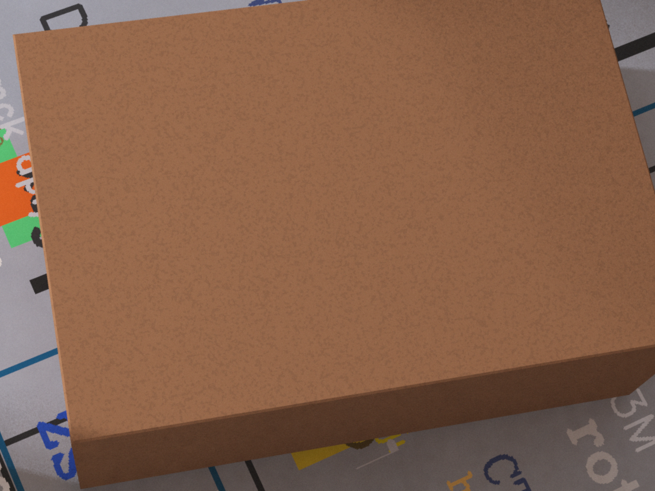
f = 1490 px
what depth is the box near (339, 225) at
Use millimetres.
553 mm
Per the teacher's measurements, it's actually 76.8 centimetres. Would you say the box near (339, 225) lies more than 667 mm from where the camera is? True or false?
True
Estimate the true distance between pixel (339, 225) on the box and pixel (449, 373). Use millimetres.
95 mm
